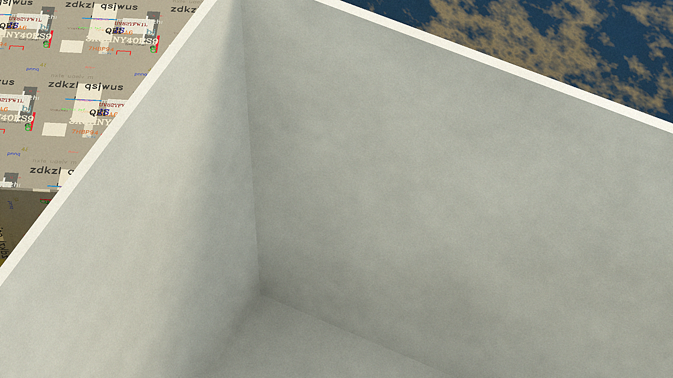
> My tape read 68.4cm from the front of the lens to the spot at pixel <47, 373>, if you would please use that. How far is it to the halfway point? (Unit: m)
0.342
